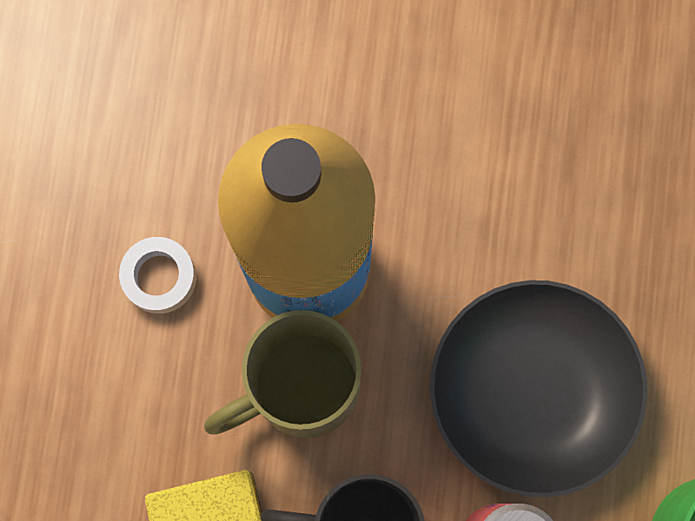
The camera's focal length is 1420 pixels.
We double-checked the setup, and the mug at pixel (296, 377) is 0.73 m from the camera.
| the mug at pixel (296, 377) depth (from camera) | 0.73 m. |
